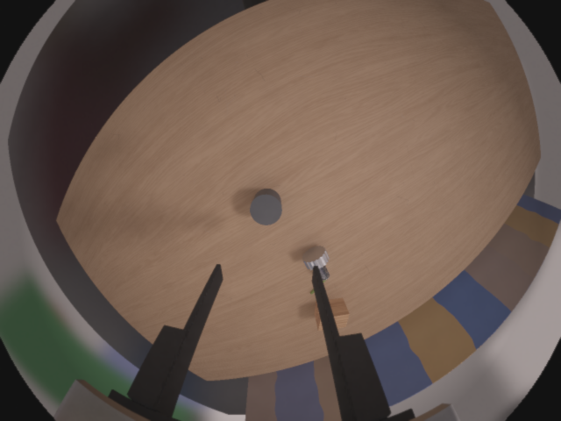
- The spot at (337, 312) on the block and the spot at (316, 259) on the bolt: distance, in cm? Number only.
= 12.7
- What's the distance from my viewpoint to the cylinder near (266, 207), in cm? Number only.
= 23.2
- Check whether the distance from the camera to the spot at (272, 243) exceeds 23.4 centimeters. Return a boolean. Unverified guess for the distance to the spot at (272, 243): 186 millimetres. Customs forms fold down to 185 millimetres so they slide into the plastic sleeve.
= True.
